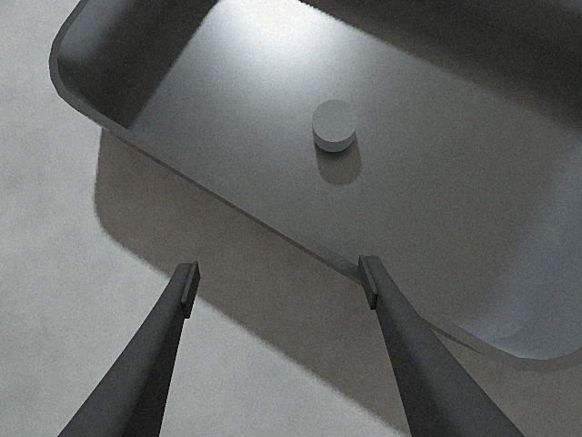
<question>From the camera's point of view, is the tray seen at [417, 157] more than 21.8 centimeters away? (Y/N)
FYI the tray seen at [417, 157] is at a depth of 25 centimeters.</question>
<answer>Y</answer>
